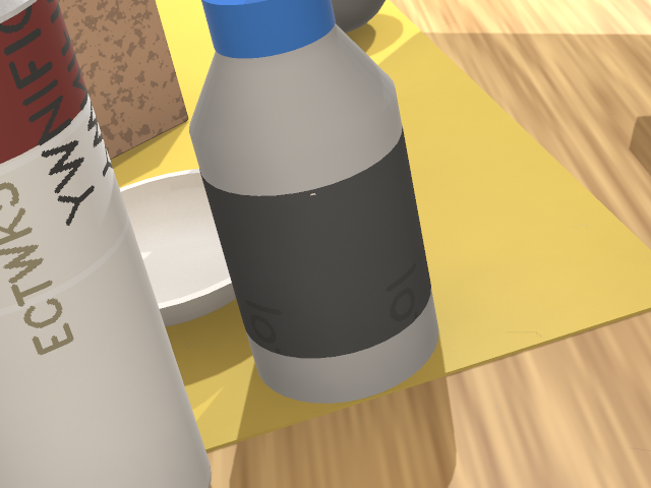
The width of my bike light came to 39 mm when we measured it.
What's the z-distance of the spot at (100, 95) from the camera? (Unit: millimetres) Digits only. 451
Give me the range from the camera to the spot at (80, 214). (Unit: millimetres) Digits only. 224
